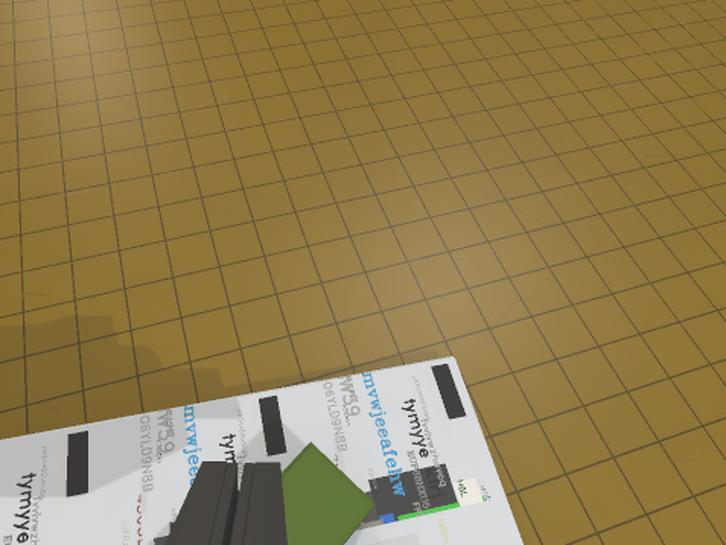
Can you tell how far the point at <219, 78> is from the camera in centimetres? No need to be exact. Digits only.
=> 30
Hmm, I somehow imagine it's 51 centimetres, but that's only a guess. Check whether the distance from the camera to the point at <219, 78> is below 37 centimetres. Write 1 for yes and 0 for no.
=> 1
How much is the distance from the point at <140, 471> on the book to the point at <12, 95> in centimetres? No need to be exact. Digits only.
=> 21
